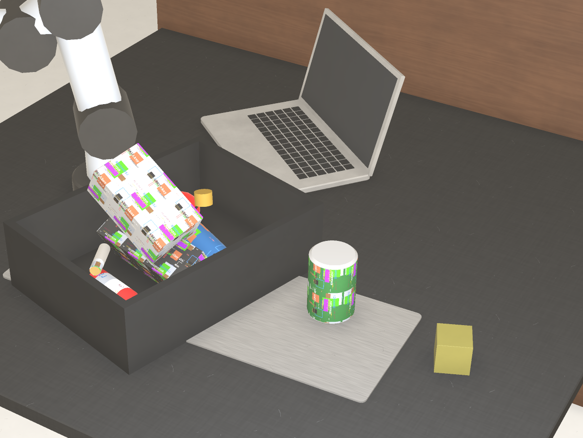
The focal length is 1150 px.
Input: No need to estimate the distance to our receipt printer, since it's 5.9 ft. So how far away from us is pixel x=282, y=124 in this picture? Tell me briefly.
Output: Close to 7.5 ft.
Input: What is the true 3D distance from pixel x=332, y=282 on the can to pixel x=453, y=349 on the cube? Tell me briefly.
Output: Just about 0.7 ft.
